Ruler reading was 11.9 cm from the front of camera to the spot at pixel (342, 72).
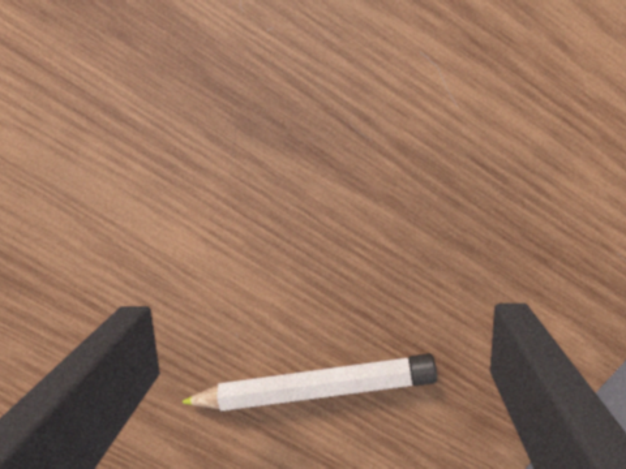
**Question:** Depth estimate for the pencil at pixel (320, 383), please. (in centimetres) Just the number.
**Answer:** 13.5

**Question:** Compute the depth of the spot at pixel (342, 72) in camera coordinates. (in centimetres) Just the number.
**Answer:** 11.9

